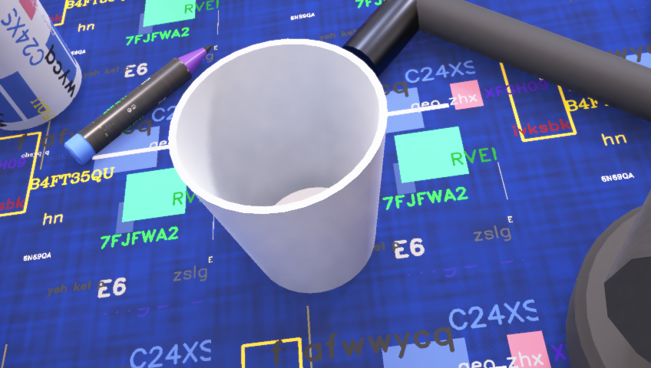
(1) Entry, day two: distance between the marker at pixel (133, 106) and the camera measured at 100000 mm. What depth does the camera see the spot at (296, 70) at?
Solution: Roughly 314 mm
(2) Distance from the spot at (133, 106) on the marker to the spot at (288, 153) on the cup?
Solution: Roughly 113 mm
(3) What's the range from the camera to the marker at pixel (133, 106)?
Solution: 100000 mm can't be right. It looks like about 410 mm.
